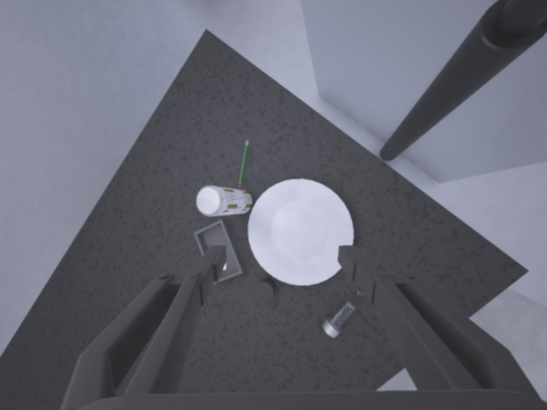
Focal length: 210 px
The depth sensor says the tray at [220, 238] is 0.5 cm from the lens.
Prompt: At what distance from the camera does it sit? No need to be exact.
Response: 0.5 cm can't be right. It looks like about 0.5 m.

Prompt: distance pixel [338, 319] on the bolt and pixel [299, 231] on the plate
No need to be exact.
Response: 0.18 m

